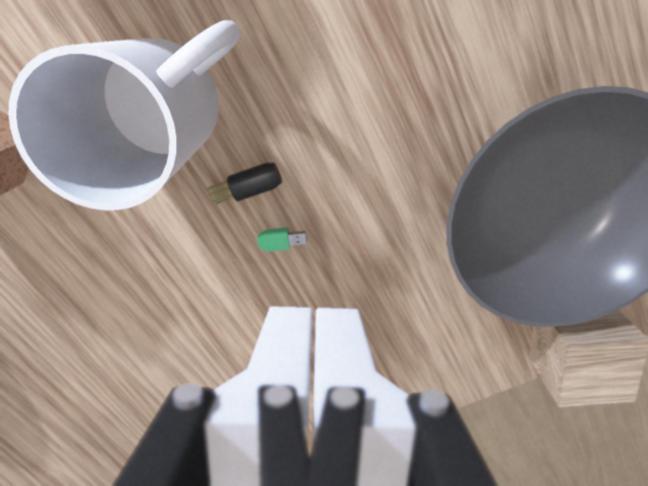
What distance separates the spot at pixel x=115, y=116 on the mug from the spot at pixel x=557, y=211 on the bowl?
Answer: 294 millimeters
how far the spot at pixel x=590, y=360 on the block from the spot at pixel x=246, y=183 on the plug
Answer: 255 millimeters
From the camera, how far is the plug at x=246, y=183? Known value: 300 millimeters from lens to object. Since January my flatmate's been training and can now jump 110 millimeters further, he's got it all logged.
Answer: 300 millimeters
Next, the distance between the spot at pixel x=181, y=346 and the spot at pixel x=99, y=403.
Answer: 97 millimeters
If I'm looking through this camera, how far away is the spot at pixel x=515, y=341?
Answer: 372 millimeters
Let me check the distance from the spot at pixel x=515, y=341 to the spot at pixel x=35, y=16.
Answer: 394 millimeters
